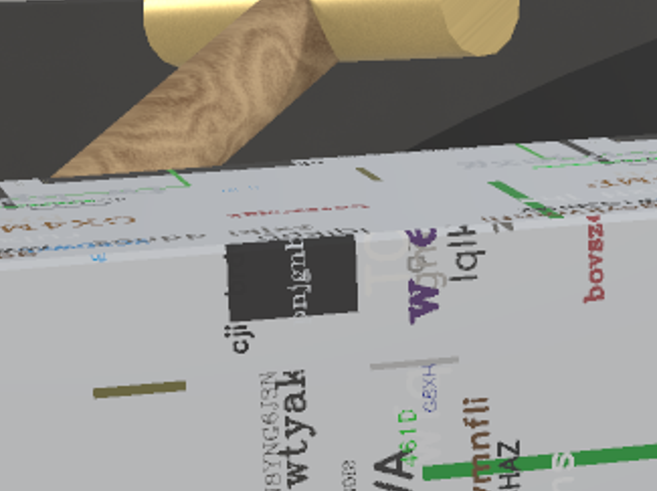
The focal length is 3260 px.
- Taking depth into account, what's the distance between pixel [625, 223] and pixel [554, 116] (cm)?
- 26.5 cm
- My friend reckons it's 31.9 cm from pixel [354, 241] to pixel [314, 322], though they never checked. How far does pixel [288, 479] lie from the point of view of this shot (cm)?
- 35.8 cm
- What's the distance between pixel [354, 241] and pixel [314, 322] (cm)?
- 1 cm
